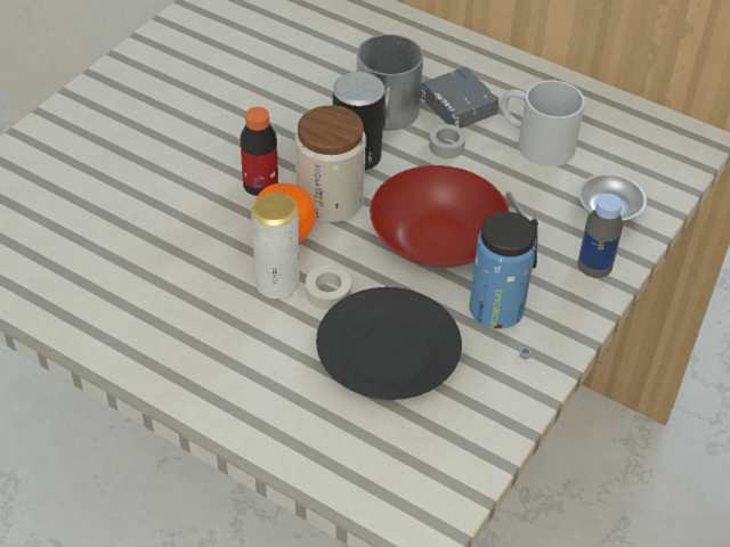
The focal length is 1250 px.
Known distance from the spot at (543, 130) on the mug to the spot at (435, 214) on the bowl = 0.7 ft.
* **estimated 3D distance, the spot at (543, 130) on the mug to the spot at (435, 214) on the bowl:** 0.7 ft
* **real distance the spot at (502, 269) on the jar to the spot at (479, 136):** 1.4 ft
